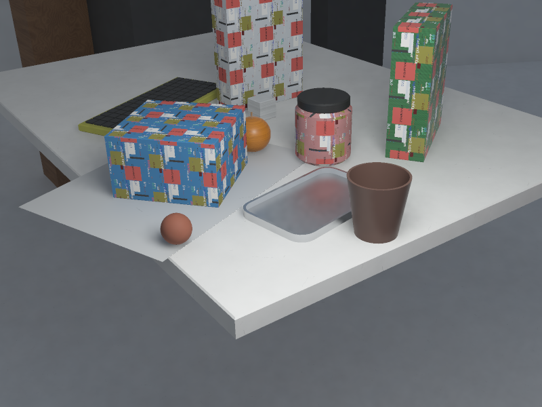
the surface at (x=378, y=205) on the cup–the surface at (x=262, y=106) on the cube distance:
46.3 centimetres
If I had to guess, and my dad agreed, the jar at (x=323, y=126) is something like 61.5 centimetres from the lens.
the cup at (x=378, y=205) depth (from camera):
80.3 centimetres
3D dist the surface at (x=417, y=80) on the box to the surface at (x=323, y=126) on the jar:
15.4 centimetres
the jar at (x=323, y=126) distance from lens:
100.5 centimetres
